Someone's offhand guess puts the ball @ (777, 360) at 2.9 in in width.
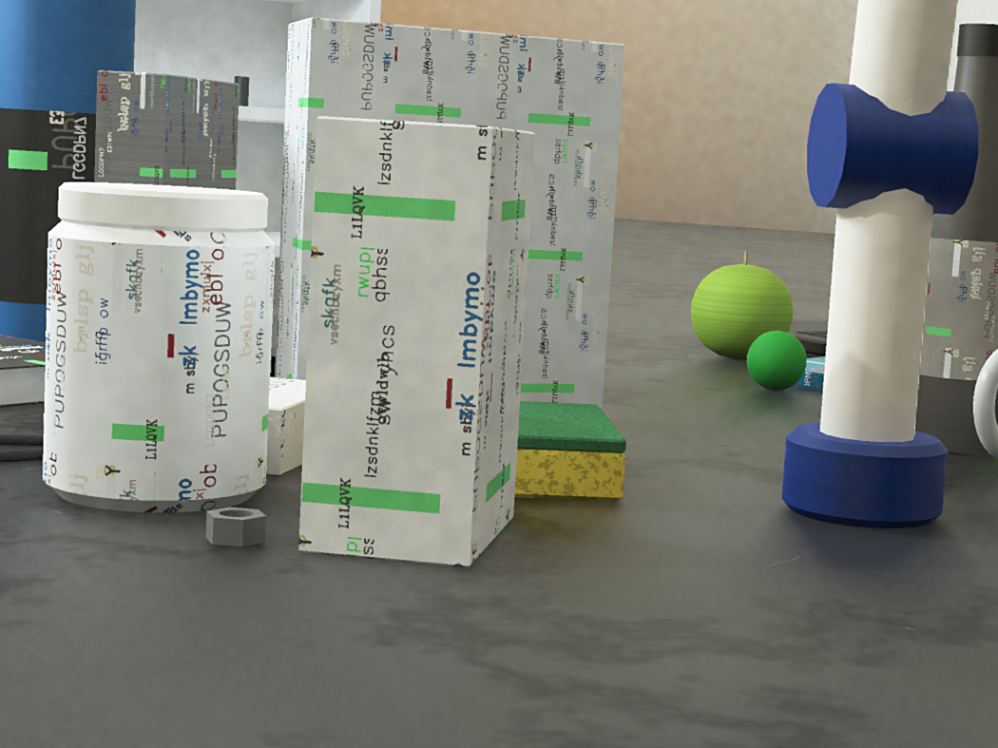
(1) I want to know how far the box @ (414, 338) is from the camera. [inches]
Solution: Estimated at 24.1 in.
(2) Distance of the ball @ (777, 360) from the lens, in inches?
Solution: About 45.1 in from the camera.
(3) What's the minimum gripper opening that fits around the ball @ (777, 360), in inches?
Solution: Something like 1.5 in.
